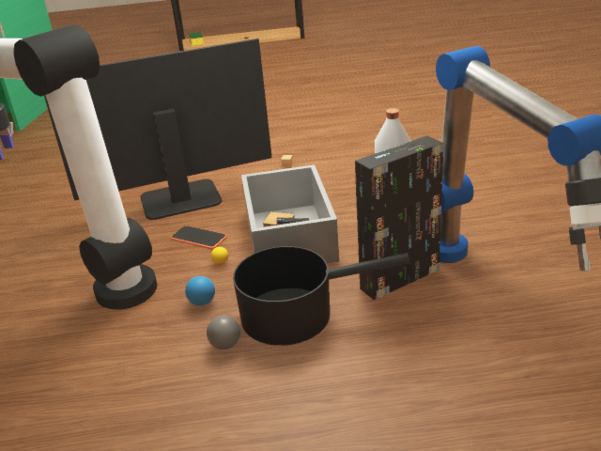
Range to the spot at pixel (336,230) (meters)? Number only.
1.6
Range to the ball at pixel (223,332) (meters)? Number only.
1.3
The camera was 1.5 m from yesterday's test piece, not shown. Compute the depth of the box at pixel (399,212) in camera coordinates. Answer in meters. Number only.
1.4
